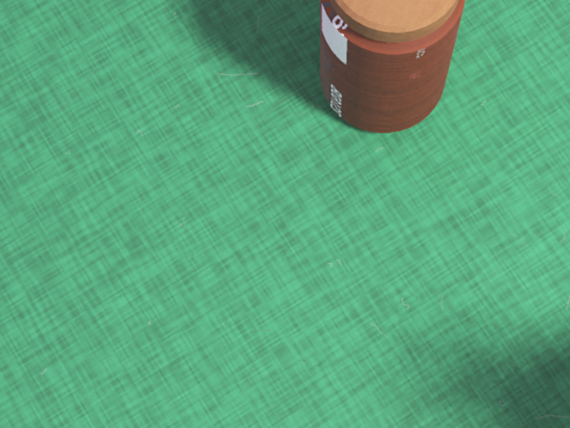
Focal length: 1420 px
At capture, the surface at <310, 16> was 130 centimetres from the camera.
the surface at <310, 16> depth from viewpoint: 130 centimetres
